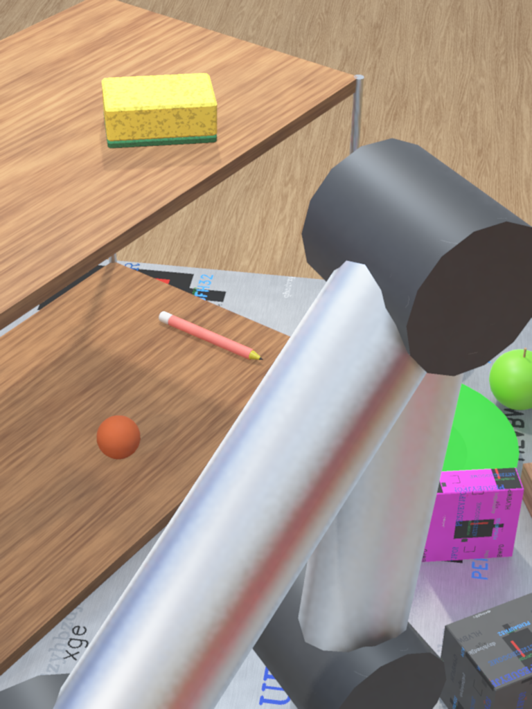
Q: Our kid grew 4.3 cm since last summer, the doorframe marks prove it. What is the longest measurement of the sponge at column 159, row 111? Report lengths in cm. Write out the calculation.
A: Distance from the camera ≈ 108.1 cm
Endpoints: (104, 113), (216, 107)
Size in pixels = √((216 - 104)² + (113 - 107)²) = 112 px
Focal length ≈ 1390 px
Physical size = distance from the camera · size in pixels / focal length = 108.1 · 112 / 1390 = 8.7 cm
